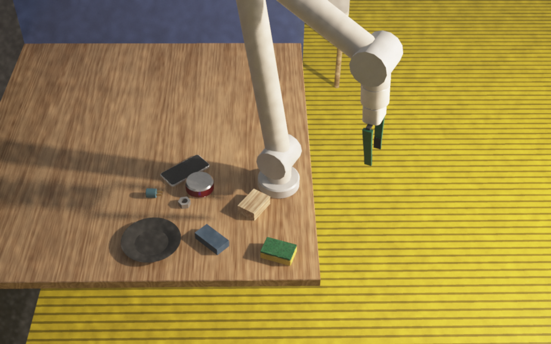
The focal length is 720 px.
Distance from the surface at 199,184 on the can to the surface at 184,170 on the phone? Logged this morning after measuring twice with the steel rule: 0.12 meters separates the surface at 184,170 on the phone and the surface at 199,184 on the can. 0.12 meters
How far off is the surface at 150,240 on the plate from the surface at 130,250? ~0.07 meters
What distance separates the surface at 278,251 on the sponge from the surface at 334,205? ~1.49 meters
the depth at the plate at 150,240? ~2.24 meters
